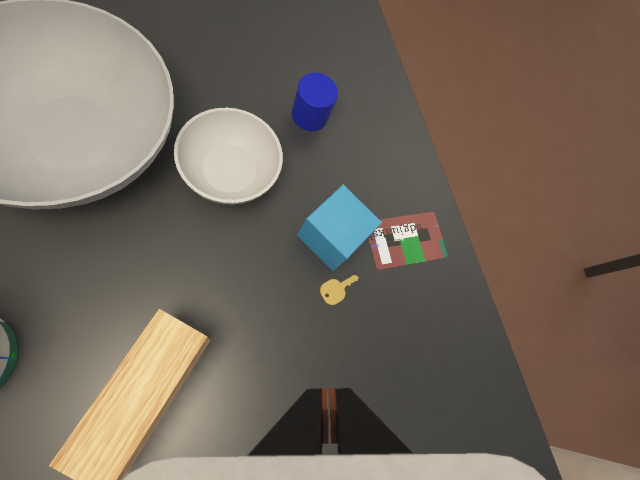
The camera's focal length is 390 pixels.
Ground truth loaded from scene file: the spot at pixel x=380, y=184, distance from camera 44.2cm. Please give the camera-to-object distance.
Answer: 44.2cm
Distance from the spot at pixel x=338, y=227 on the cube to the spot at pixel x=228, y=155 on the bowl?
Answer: 14.3cm
